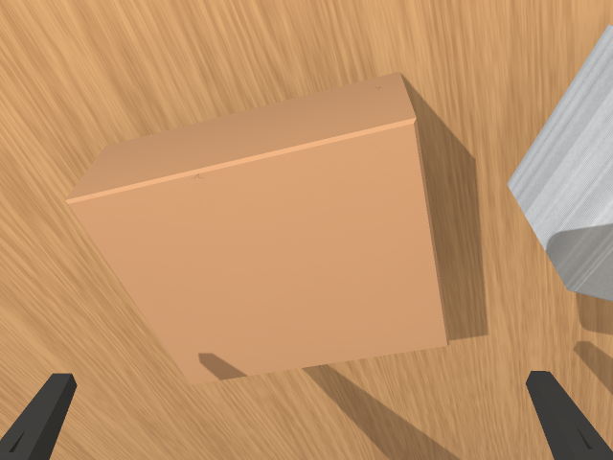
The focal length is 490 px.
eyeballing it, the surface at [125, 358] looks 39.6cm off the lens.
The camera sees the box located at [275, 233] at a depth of 12.3cm.
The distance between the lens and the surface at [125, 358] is 20.1cm.
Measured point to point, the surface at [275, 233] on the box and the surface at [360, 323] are 4cm apart.
